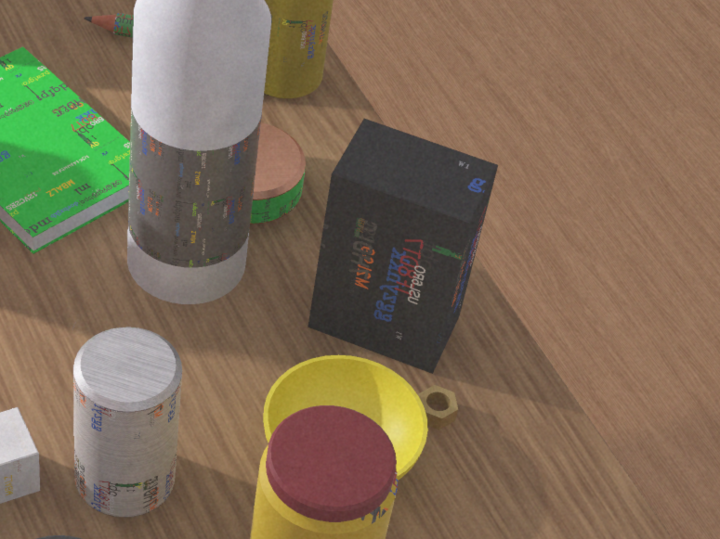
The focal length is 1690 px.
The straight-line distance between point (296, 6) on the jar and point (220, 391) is 0.32 m.
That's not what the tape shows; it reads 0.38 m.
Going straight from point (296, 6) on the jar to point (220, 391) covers 0.38 m.
